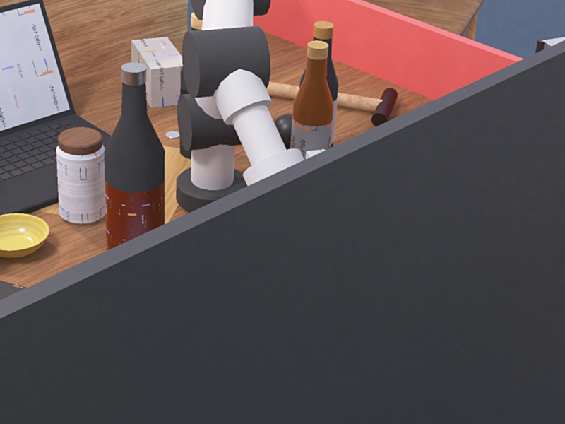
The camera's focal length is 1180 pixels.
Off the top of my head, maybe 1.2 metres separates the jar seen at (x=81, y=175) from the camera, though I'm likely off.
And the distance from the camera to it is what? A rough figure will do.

About 1.6 metres.

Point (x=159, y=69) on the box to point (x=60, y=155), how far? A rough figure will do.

About 0.4 metres.

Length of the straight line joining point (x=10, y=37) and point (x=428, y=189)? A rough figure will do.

About 0.9 metres.

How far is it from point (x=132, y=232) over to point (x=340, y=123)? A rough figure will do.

About 0.6 metres.

